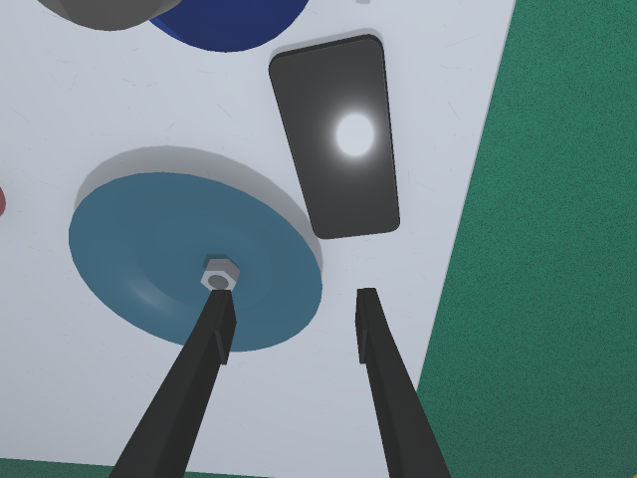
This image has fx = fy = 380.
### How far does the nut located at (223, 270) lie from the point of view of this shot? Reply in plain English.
It's 14.3 inches away.

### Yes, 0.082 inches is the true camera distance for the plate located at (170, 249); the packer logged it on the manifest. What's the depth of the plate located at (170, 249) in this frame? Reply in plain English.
About 14.7 inches, going by the photo. Is 0.082 inches a typo?

